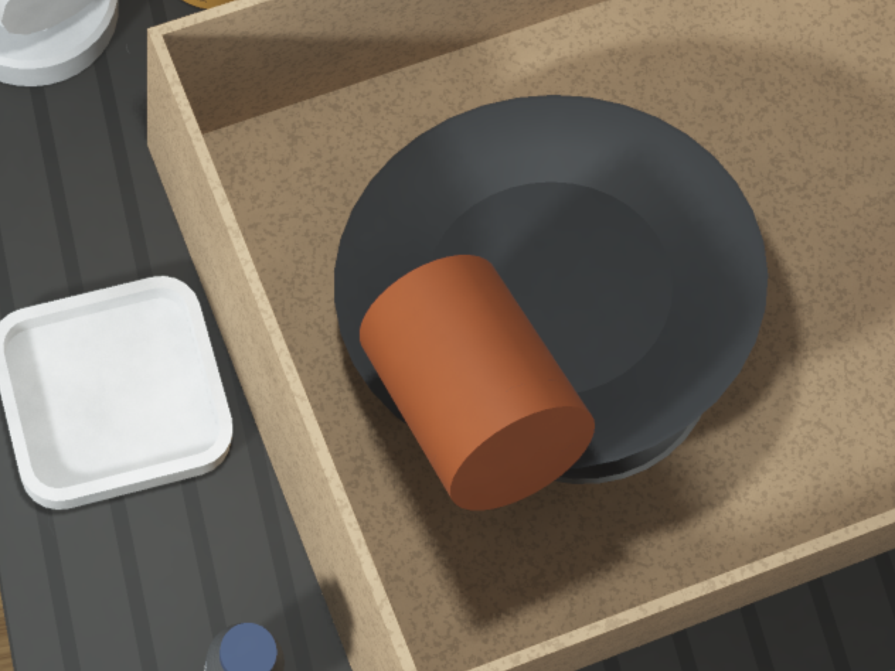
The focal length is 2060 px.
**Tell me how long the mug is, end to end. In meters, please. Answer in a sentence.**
The true length of the mug, not its pixel size, is 0.132m.

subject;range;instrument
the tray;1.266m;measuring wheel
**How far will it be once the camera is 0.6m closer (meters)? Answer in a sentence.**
Going by the figure you gave, it's 0.666m.

